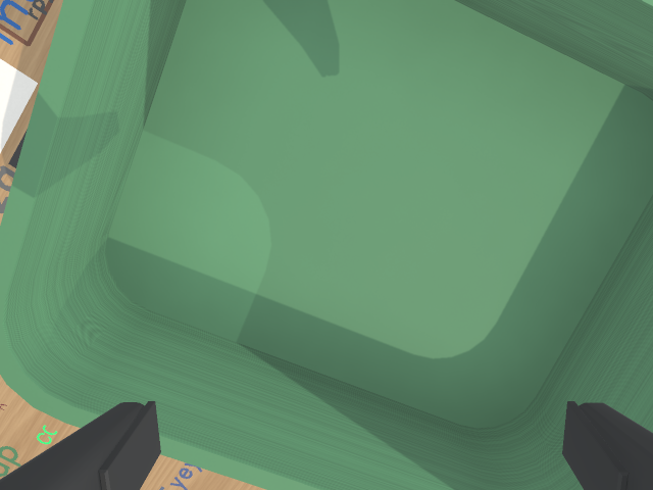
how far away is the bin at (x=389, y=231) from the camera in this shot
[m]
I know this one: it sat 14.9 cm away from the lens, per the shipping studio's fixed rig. 0.149 meters
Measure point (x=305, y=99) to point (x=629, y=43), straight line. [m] 0.076 meters
